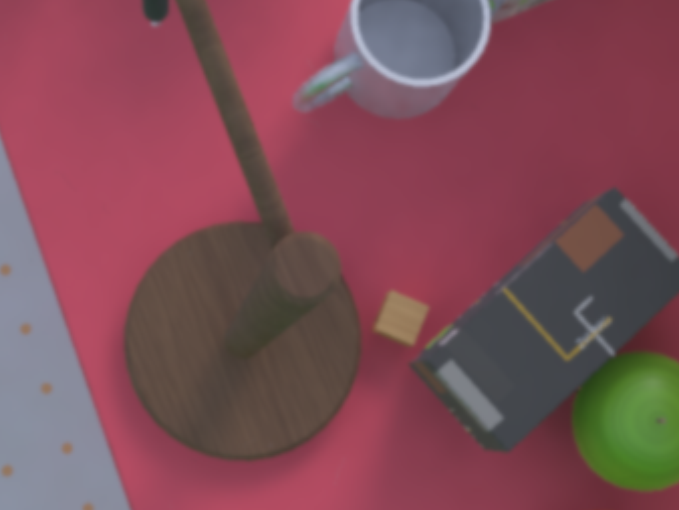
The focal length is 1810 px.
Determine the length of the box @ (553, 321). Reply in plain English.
I'd put the box @ (553, 321) at 14.1 centimetres.
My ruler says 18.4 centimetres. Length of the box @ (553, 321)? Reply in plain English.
You said it's 18.4 centimetres.
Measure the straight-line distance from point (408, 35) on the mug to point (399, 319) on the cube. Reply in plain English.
I get 20.8 centimetres.
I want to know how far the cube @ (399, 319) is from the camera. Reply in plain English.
That's 125.3 centimetres.
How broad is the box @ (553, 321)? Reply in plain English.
8.8 centimetres
